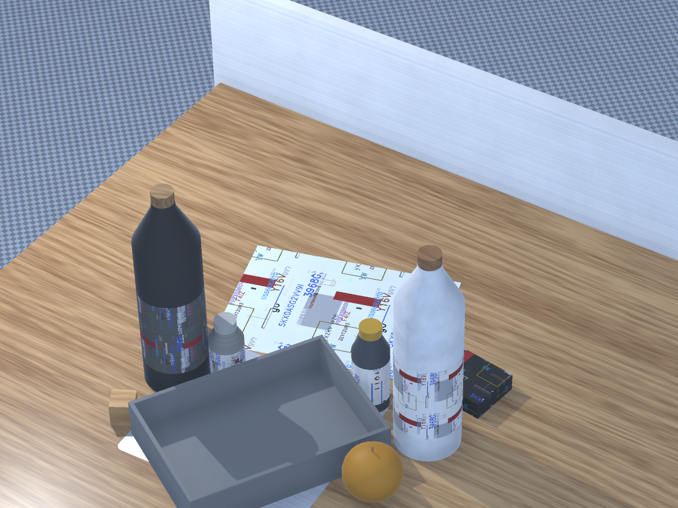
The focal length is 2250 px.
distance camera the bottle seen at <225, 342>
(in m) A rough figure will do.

Maybe 2.9 metres.

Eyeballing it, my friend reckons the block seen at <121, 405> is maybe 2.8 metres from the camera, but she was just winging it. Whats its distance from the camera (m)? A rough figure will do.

Depth: 2.9 metres.

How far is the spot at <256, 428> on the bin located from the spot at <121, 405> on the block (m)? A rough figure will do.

I get 0.2 metres.

